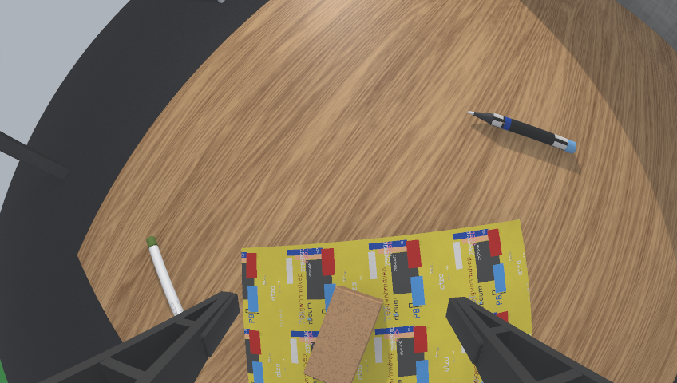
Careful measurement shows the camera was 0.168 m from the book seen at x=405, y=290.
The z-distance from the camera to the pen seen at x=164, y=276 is 0.205 m.
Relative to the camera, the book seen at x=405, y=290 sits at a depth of 0.168 m.
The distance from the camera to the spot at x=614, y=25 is 0.211 m.
